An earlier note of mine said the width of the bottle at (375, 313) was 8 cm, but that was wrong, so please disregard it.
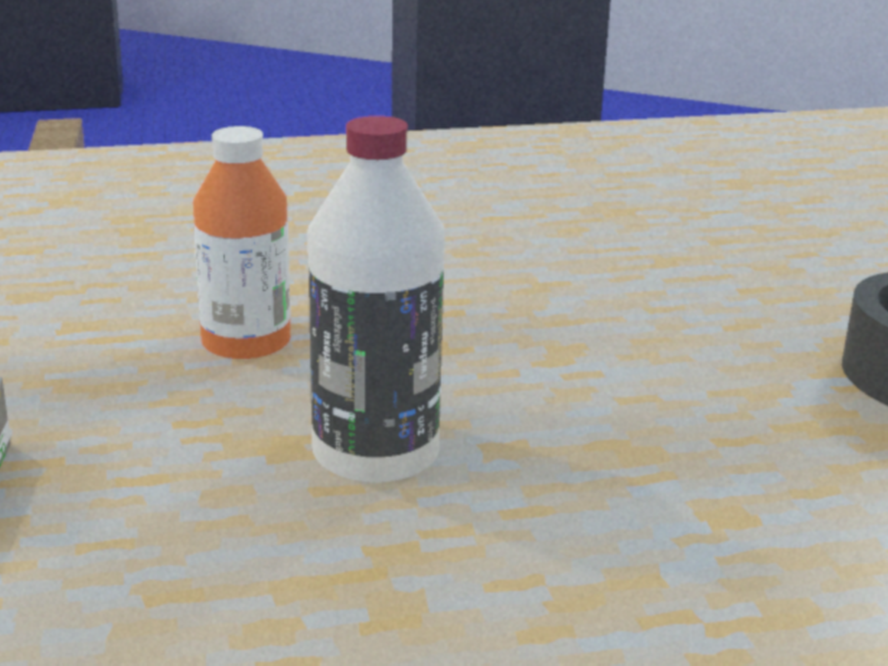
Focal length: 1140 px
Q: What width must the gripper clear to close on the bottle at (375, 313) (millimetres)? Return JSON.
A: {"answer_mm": 67}
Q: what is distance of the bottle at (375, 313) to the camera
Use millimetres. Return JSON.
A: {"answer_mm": 559}
